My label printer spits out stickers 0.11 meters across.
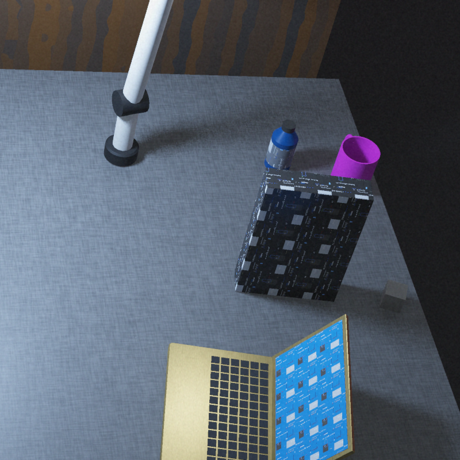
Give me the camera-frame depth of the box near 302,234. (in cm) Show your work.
True size ≈ 21.6 cm
Opposite edges: (247, 228), (357, 242)
Size in the image = √((357 − 247)² + (242 − 228)²) = 111 px
Focal length ≈ 1310 px
Depth = focal length × true size / size in the image = 1310 × 21.6 / 111 = 254.9 cm
